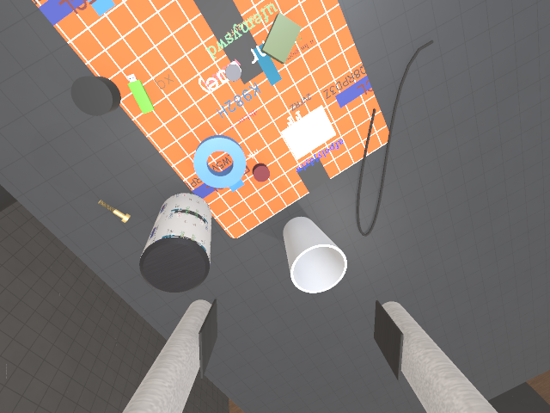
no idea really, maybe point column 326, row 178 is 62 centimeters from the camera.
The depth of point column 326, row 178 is 40.4 centimeters.
